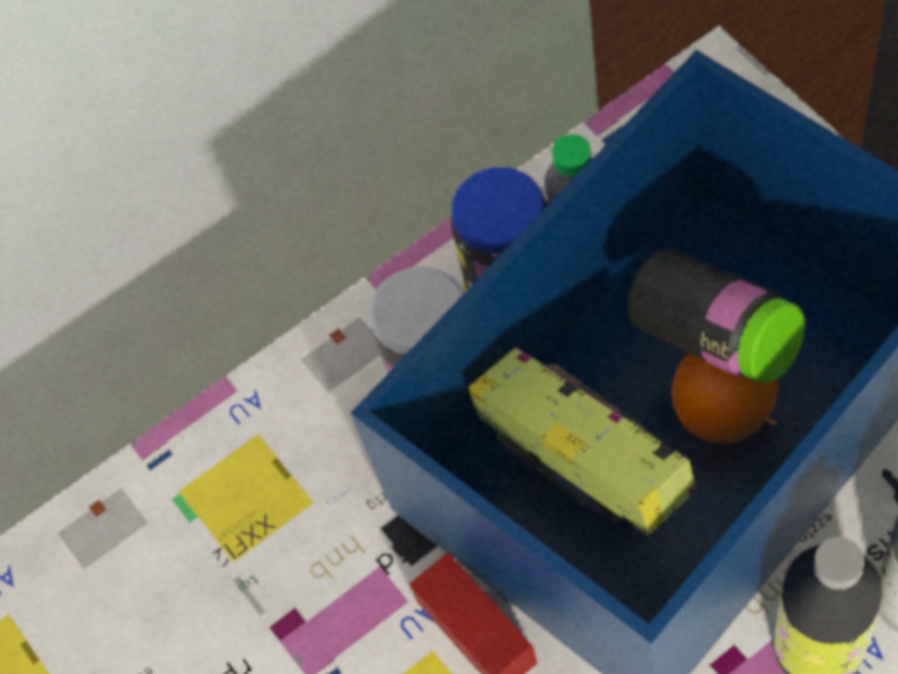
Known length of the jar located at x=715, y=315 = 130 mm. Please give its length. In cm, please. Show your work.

True size ≈ 13.0 cm (given)
There's nothing to calculate: the length is 13.0 cm.
